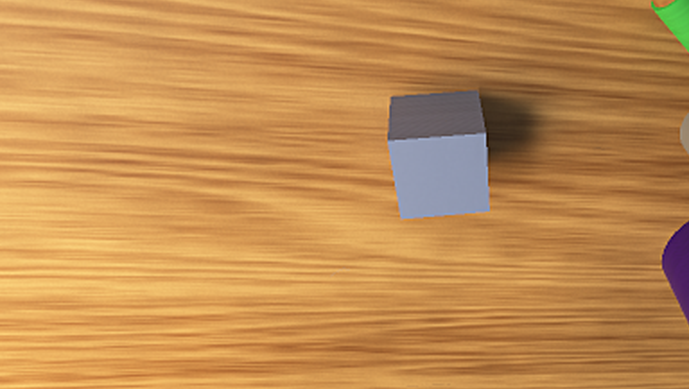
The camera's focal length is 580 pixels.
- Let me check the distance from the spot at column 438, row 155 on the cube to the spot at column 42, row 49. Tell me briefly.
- approx 13.4 cm
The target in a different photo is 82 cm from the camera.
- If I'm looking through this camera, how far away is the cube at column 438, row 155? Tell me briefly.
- It's 19.9 cm away.
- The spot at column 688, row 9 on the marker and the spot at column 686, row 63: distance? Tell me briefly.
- ~3.2 cm
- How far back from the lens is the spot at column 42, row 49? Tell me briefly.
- Somewhere near 23.2 cm.
